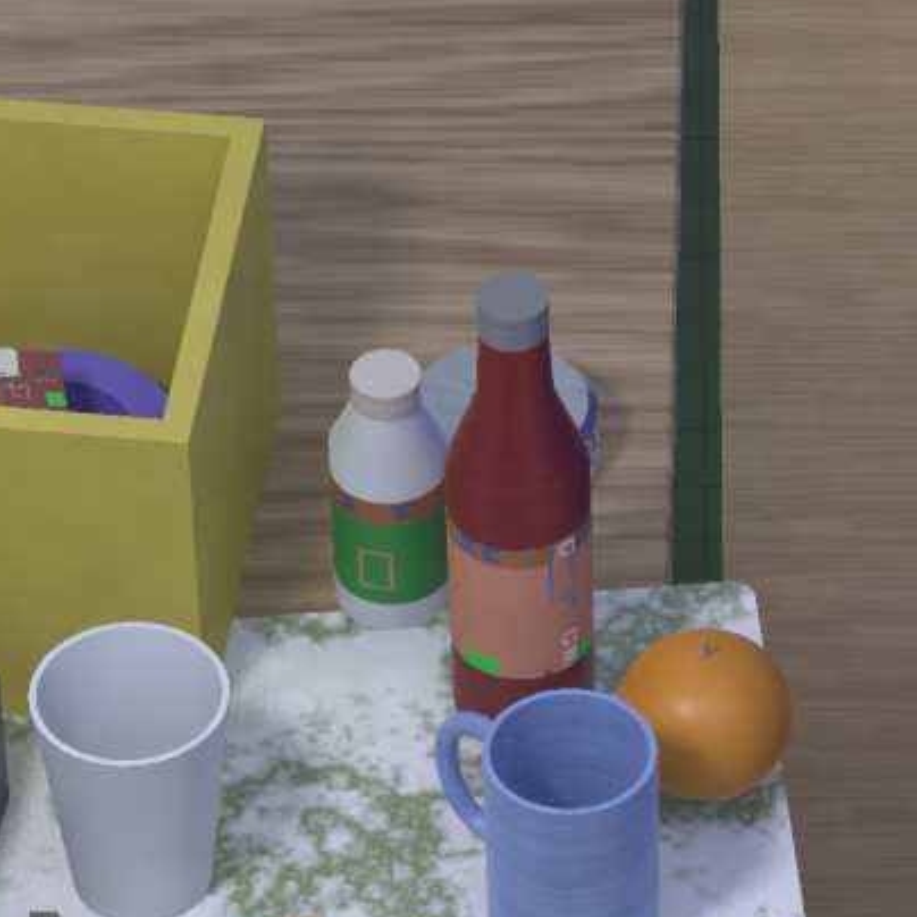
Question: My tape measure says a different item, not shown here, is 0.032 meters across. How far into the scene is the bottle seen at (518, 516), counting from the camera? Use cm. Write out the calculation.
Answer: Physical span ≈ 5.9 cm
Edge pixels: (445, 498), (588, 492)
Apparent span = √((588 - 445)² + (498 - 492)²) = 143 px
Focal length ≈ 9030 px
Distance = focal length · physical span / apparent span = 9030 · 5.9 / 143 = 372.6 cm
